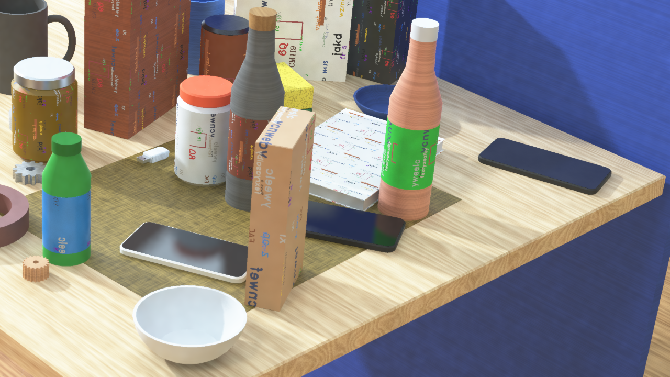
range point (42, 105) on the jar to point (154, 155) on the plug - 15 centimeters
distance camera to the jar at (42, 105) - 164 centimeters
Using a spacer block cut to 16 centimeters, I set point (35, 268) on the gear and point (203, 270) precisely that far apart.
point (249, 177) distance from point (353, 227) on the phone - 12 centimeters
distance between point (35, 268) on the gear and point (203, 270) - 16 centimeters
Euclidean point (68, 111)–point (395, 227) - 38 centimeters
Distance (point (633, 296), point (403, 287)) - 50 centimeters
